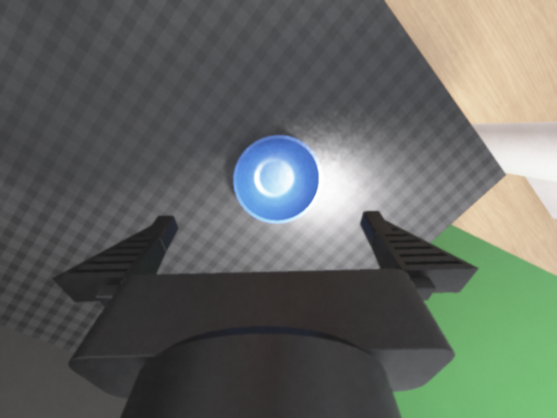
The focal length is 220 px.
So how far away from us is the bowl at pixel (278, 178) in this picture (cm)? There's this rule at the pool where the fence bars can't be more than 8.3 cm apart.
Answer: 25.2
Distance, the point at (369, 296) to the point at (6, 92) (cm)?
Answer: 33.7
